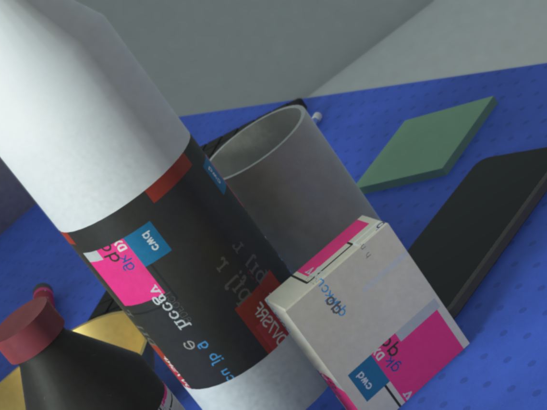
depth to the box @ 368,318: 0.612 metres
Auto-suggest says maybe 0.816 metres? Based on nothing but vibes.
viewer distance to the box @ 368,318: 0.612 metres
